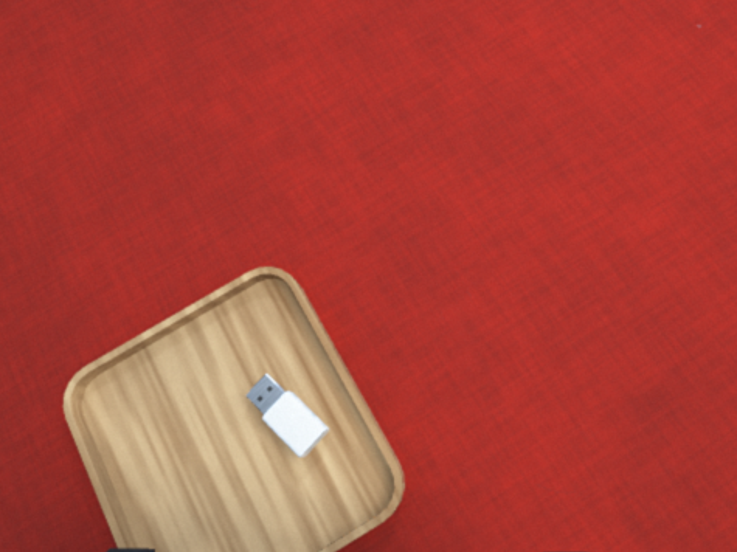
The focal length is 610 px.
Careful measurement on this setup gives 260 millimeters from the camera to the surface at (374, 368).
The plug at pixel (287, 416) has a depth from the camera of 246 millimeters.
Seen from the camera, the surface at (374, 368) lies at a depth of 260 millimeters.
